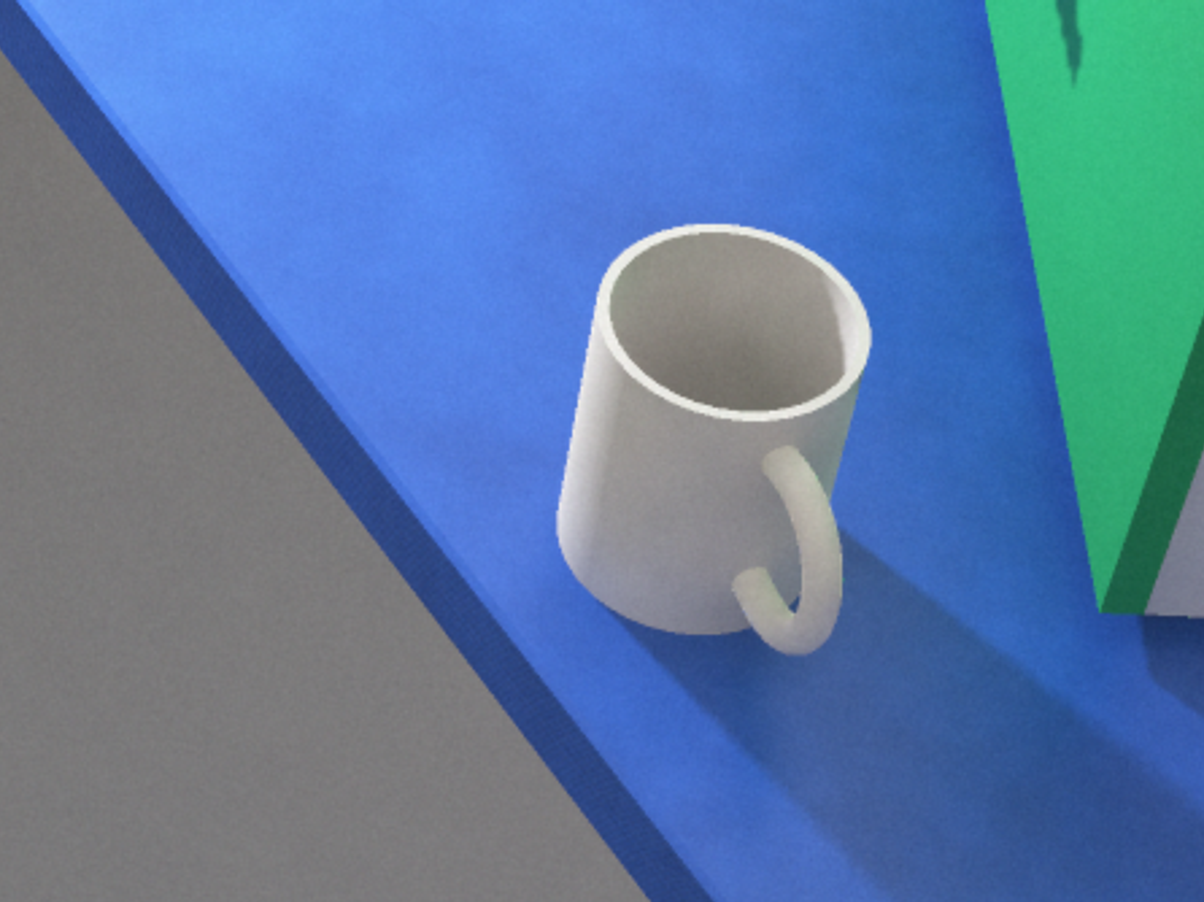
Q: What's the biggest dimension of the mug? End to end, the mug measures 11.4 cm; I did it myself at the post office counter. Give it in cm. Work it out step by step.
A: Real size = 11.4 cm (as stated)
No estimate is needed, so the answer is 11.4 cm.
